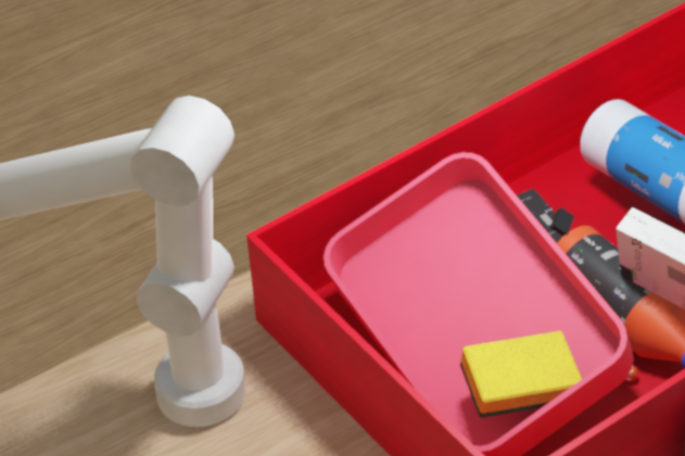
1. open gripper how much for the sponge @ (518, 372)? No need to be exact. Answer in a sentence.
I'd estimate 7 cm.
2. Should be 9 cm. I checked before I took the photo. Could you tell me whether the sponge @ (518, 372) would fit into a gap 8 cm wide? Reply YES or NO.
NO
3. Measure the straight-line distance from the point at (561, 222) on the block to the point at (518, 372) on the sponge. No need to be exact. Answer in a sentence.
It comes to 28 cm.
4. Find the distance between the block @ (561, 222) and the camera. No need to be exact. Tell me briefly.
272 cm.
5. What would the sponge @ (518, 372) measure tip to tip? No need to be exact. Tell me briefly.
14 cm end to end.
